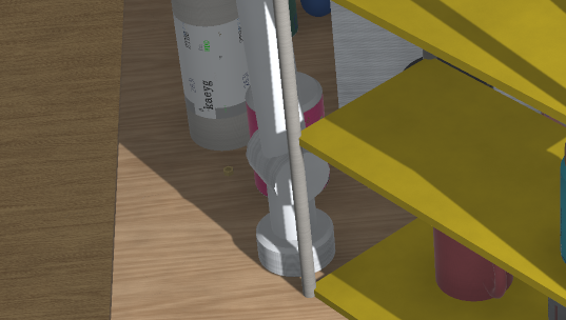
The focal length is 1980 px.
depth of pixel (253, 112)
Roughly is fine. That's 188 centimeters.
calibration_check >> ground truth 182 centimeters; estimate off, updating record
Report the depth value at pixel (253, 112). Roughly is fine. Using the given value, 182 centimeters.
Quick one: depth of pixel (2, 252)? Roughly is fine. It's 309 centimeters away.
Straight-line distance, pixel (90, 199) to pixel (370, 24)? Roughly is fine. I get 137 centimeters.
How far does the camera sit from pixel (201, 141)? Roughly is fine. It's 195 centimeters away.
